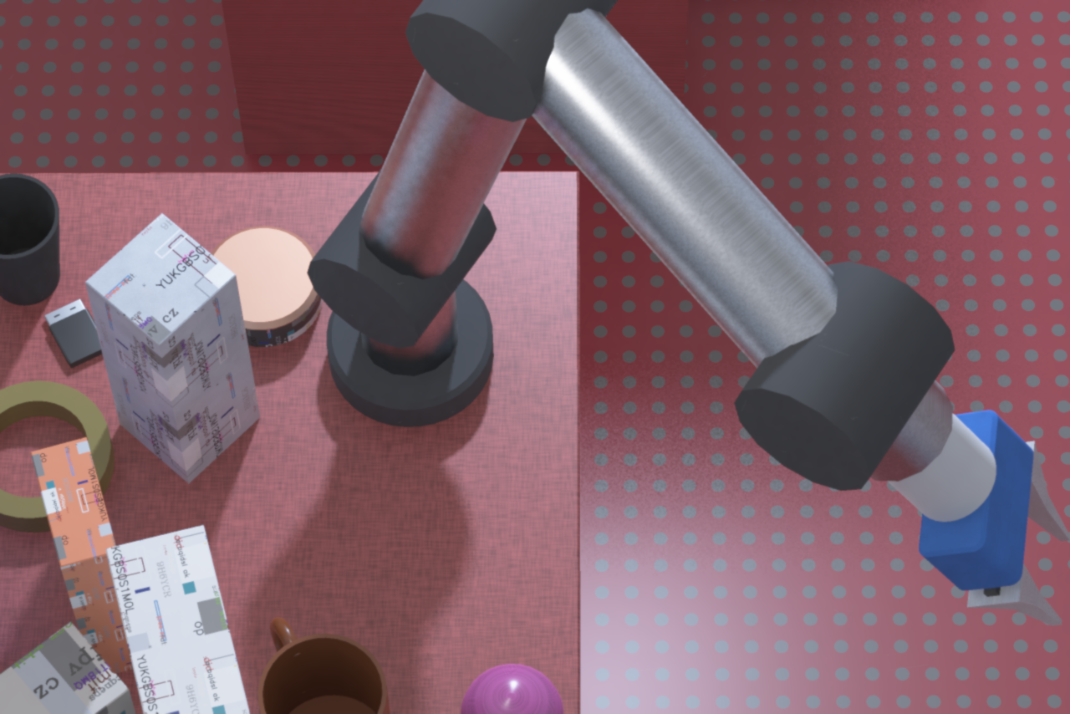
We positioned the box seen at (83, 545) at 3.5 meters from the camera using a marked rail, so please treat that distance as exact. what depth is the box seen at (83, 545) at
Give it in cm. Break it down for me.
Depth: about 350.0 cm, as given
No estimate is needed, so the answer is 350.0 cm.
